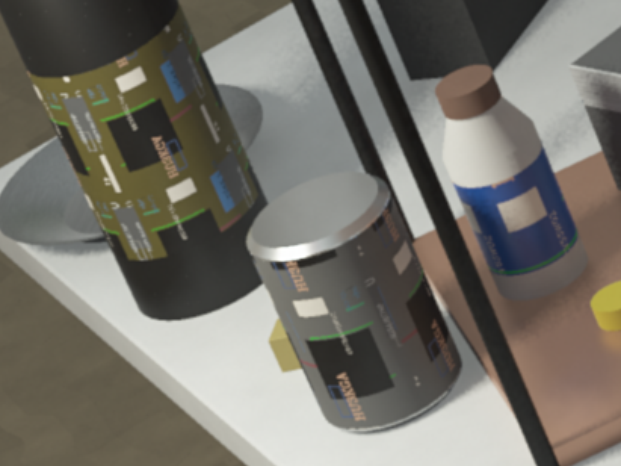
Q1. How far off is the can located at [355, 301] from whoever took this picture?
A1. around 6.3ft

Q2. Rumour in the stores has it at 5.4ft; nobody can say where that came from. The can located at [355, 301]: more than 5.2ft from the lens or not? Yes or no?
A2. yes

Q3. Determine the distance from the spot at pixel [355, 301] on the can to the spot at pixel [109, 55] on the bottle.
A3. around 0.8ft

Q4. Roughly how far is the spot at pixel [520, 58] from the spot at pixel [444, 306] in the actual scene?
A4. around 0.9ft

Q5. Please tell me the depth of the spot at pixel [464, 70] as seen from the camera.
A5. around 6.5ft

